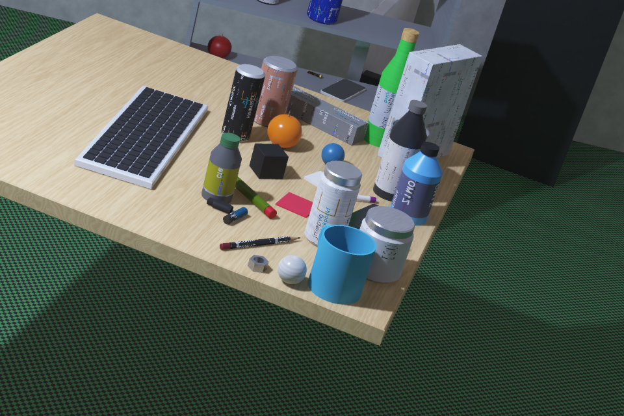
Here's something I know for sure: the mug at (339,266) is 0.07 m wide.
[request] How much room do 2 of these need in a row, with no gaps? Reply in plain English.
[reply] Going by the figure you gave, it's 0.14 m.
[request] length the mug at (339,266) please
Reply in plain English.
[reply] Along its longest axis, the mug at (339,266) measures 0.1 m.
